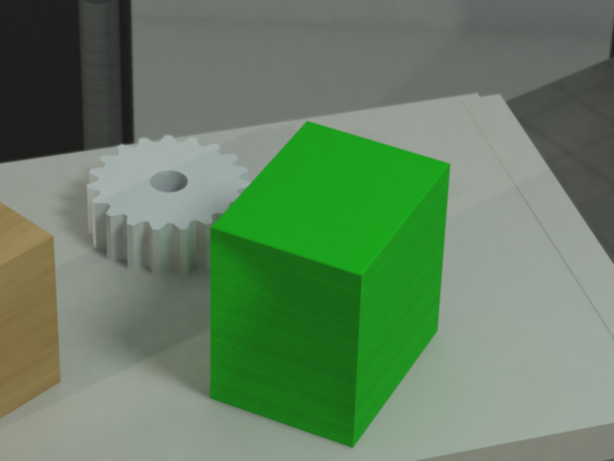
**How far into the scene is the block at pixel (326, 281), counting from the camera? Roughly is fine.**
Maybe 68 centimeters.

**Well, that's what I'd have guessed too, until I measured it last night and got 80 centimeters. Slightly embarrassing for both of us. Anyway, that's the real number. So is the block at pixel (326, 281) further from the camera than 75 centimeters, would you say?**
yes

